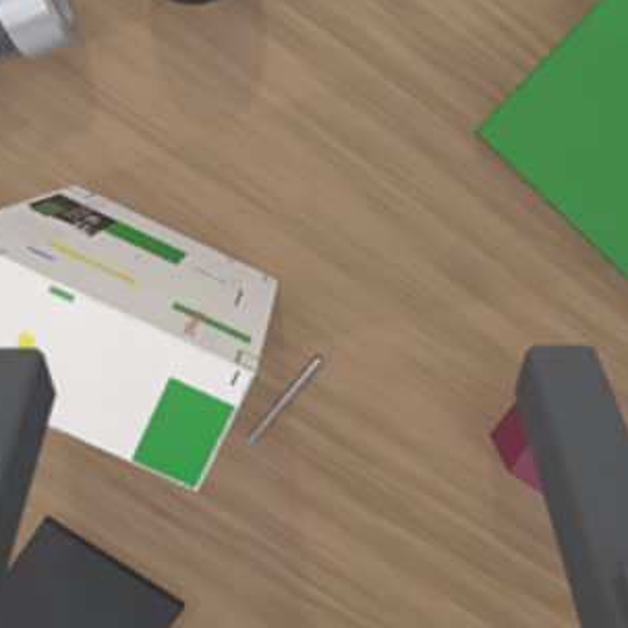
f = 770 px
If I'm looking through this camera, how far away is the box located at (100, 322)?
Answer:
about 168 millimetres
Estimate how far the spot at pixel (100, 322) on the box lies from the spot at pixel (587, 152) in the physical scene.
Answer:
about 162 millimetres
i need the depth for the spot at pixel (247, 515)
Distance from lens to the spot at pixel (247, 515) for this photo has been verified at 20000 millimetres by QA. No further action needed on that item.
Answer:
About 285 millimetres, going by the photo. Is 20000 millimetres a typo?
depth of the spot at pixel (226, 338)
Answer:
about 184 millimetres
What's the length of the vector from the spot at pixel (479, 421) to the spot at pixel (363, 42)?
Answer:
about 136 millimetres
